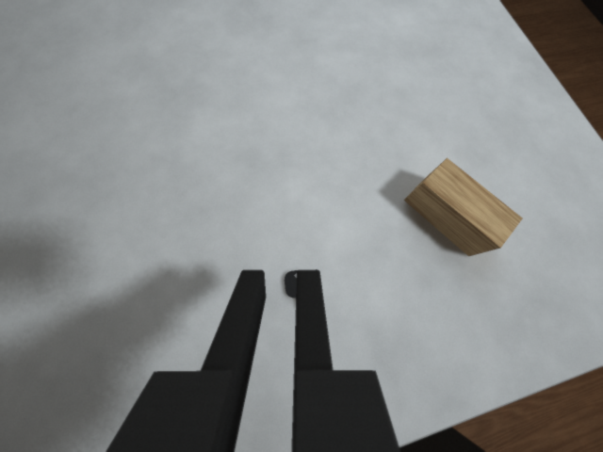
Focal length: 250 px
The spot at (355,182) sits 242 mm from the camera.
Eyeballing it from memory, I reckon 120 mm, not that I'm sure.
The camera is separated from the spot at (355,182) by 242 mm.
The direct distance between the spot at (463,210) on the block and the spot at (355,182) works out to 93 mm.
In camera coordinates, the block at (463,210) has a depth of 200 mm.
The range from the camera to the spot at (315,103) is 269 mm.
